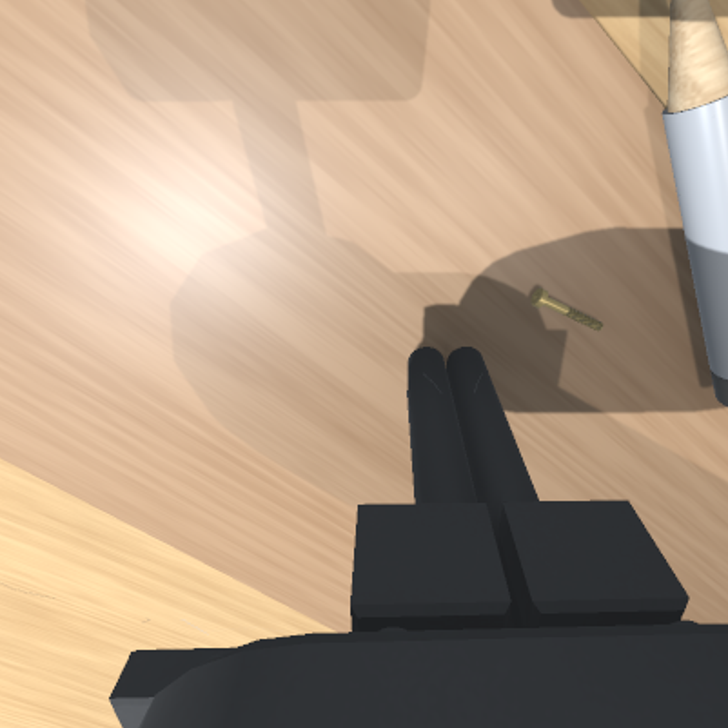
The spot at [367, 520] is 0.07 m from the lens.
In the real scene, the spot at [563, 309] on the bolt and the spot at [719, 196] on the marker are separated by 0.04 m, point to point.
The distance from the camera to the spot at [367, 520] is 0.07 m.
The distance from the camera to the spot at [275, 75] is 0.1 m.
